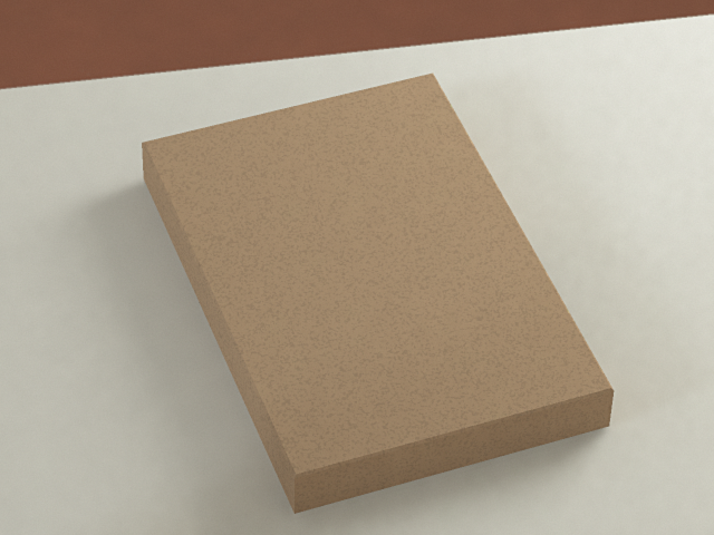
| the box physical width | 5 inches |
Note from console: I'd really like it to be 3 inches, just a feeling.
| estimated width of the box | 5 inches |
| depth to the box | 38 inches |
